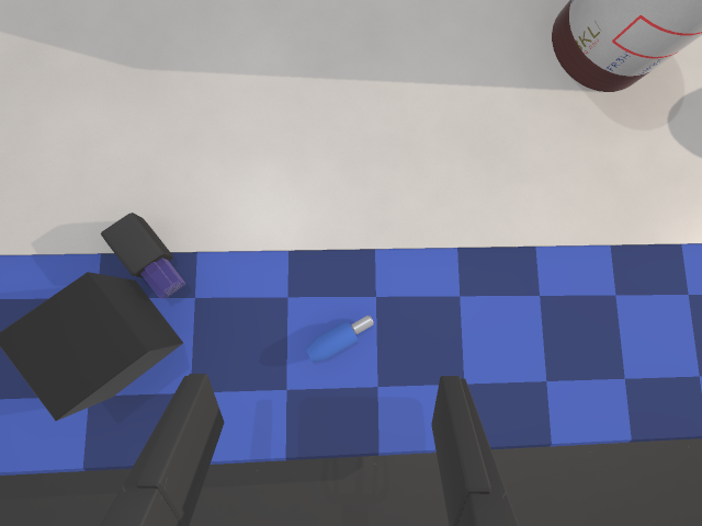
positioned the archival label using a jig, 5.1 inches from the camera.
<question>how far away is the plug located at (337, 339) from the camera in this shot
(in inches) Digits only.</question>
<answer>6.7</answer>
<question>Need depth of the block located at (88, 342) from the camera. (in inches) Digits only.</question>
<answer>5.3</answer>
